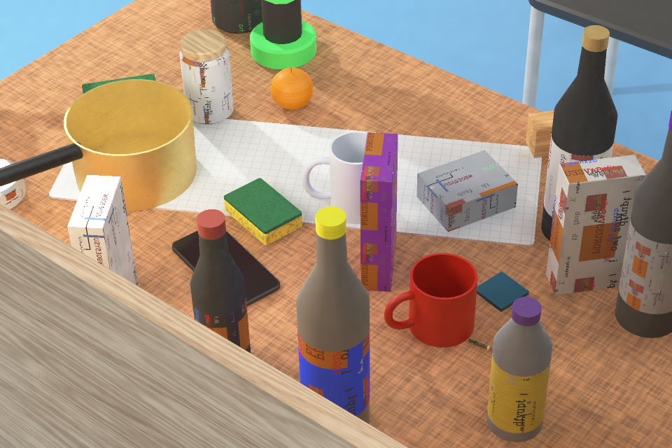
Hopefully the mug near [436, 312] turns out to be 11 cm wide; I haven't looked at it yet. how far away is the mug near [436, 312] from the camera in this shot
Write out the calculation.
True span ≈ 8.9 cm
Opposite edges: (409, 284), (475, 315)
Span in pixels = √((475 - 409)² + (315 - 284)²) = 73 px
Focal length ≈ 1340 px
Depth = focal length × true span / span in pixels = 1340 × 8.9 / 73 = 163.4 cm
